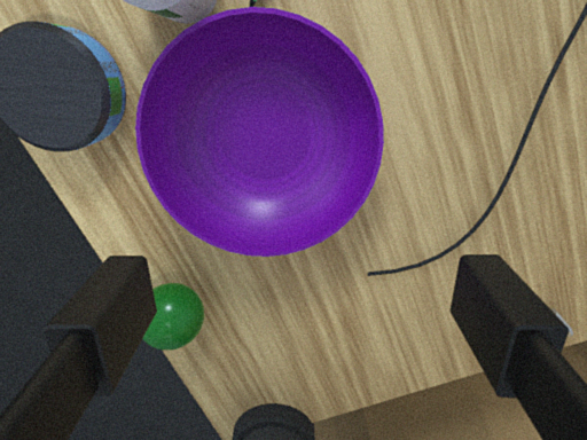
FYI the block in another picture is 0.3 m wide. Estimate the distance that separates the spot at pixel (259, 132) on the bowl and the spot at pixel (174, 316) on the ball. 0.162 m.
